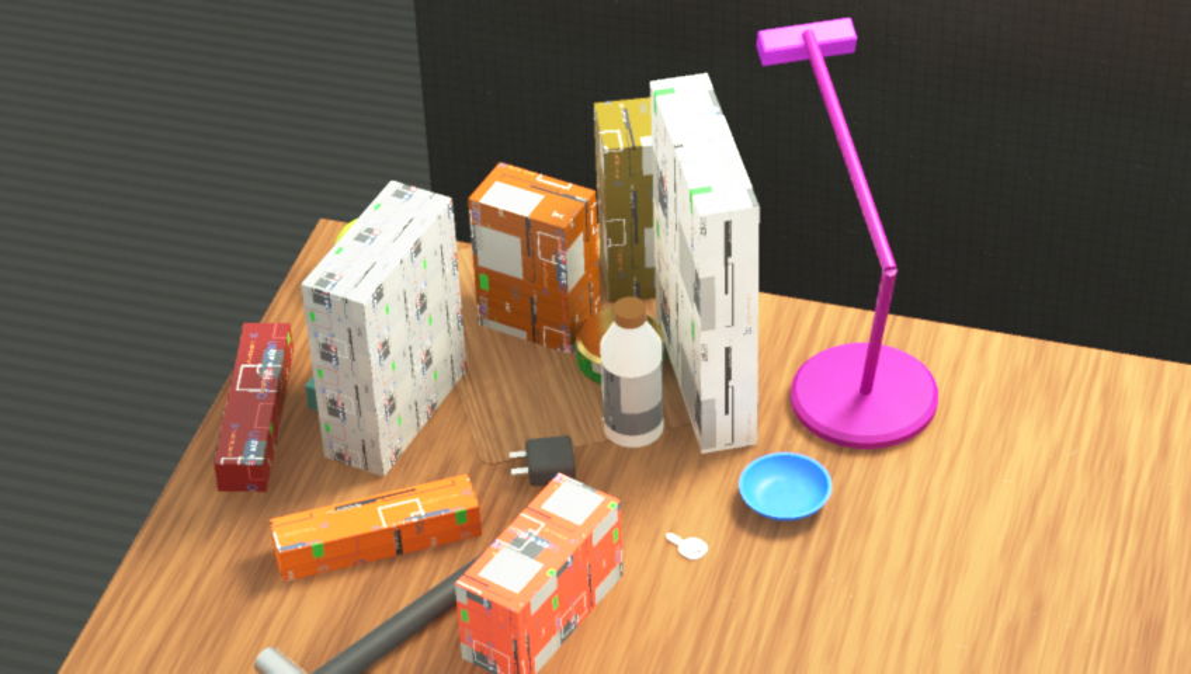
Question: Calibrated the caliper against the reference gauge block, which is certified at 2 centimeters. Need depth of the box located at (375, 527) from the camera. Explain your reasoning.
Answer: True size ~ 5.6 cm
Endpoints: (369, 497), (383, 558)
Apparent size = sqrt((383 - 369)**2 + (558 - 497)**2) = 63 px
Focal length ~ 2800 px
Depth = focal length * true size / apparent size = 2800 * 5.6 / 63 = 248.9 cm
